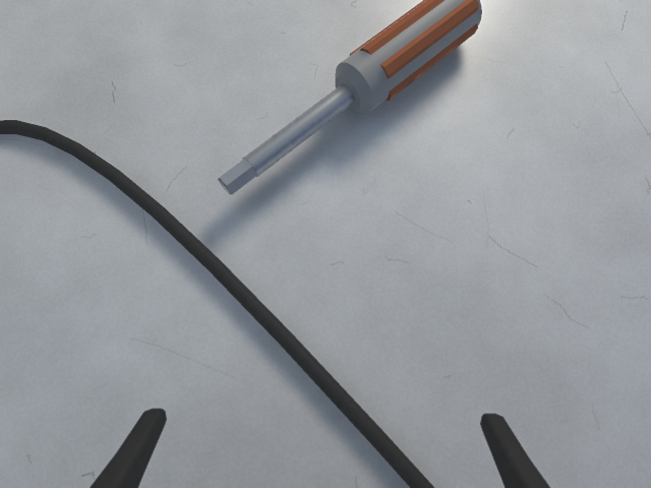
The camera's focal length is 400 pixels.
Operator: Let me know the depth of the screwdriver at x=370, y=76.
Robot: 12.4 centimeters
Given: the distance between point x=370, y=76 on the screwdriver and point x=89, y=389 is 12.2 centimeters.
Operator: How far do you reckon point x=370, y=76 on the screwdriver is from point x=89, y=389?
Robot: 12.2 centimeters
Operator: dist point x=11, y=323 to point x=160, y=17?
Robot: 11.8 centimeters
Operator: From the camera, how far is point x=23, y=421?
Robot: 10.9 centimeters
